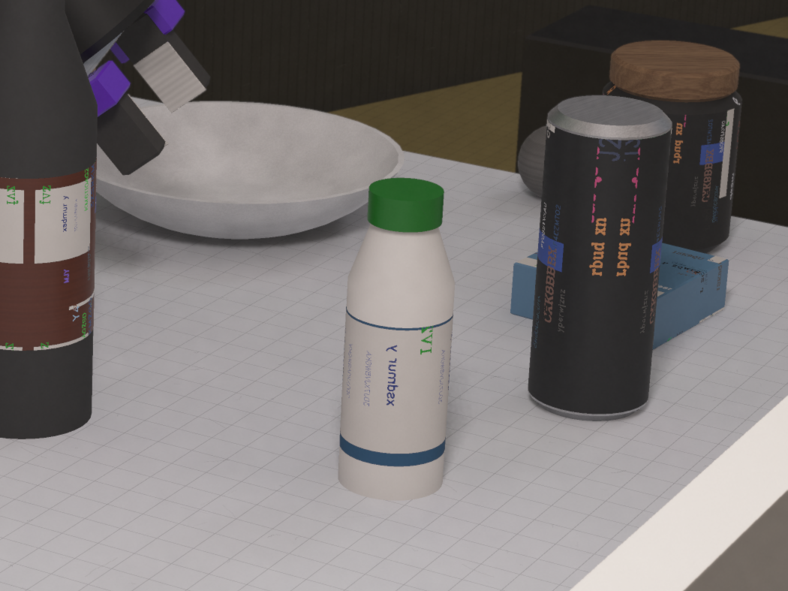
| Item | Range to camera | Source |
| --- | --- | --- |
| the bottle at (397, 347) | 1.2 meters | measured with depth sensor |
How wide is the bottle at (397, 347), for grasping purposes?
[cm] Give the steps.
Depth = 120.0 cm (given)
Opposite edges: (344, 336), (451, 342)
Span in pixels = √((451 − 344)² + (342 − 336)²) = 107 px
Focal length ≈ 3010 px
Real span = depth × span in pixels / focal length = 120.0 × 107 / 3010 = 4.3 cm
